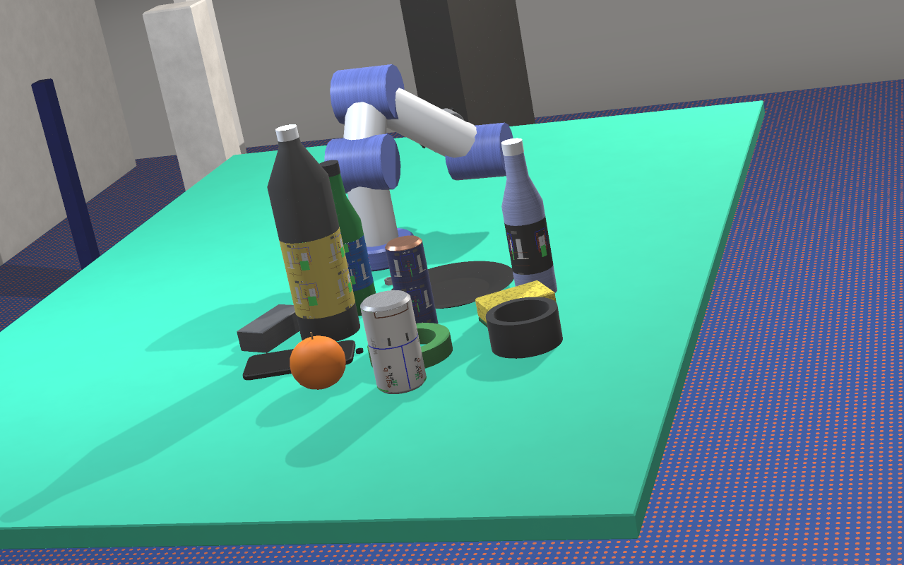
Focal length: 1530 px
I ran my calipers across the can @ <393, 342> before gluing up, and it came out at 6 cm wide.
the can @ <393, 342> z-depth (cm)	183
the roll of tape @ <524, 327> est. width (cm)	9
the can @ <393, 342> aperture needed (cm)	6
